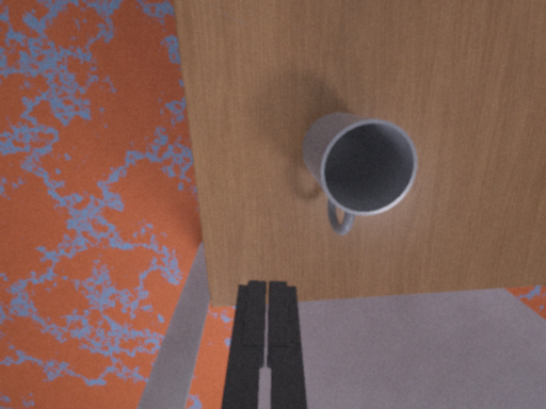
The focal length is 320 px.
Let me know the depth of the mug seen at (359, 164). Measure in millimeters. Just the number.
369
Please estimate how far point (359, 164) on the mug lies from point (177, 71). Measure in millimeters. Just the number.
889
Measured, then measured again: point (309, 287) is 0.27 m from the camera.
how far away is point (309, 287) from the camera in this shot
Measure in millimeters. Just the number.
270
